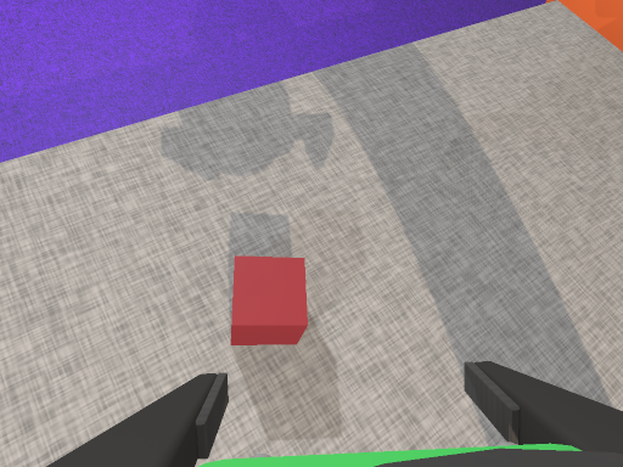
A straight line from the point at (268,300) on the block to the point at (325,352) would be 5.5 centimeters long.
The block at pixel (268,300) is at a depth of 20.8 centimeters.
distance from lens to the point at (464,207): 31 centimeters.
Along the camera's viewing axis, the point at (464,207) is 31 centimeters out.
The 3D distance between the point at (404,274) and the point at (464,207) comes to 8.1 centimeters.
